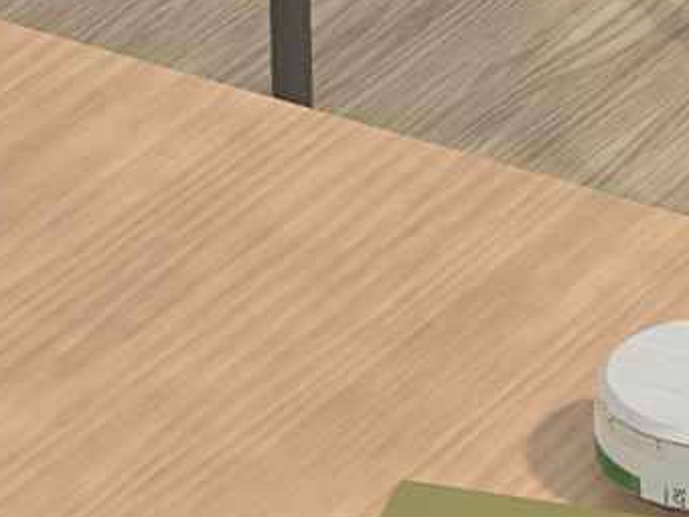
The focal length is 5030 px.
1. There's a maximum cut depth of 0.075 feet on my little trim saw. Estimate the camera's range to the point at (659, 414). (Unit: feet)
Looks like 5.7 feet.
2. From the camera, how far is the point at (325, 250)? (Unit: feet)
The camera is 6.2 feet from the point at (325, 250).
